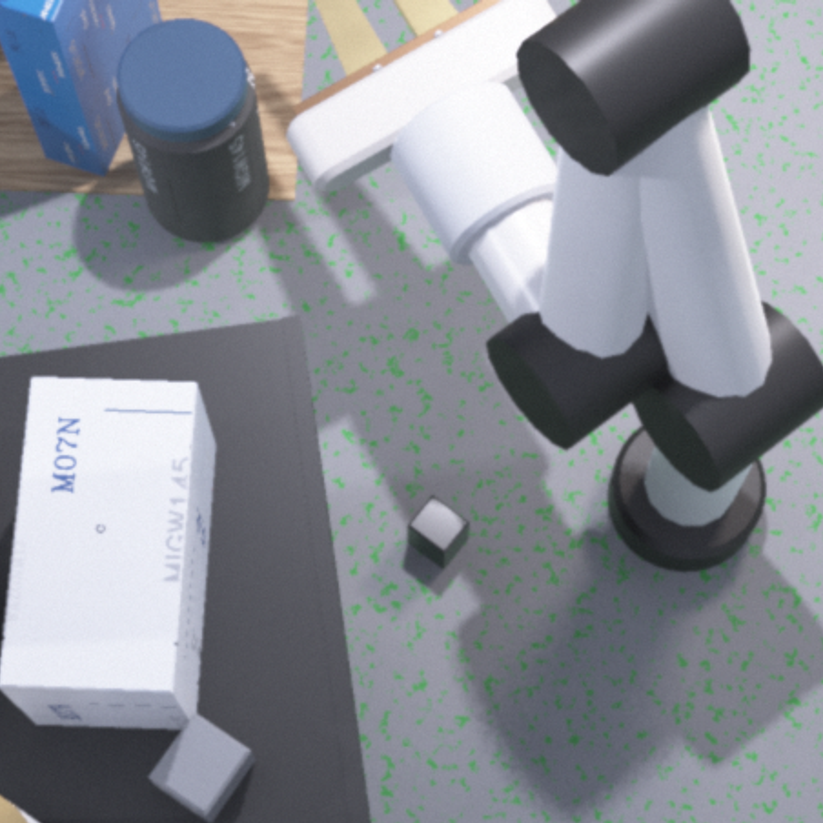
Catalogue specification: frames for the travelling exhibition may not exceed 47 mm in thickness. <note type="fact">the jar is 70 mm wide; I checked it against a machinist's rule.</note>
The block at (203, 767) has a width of 29 mm.
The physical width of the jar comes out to 70 mm.
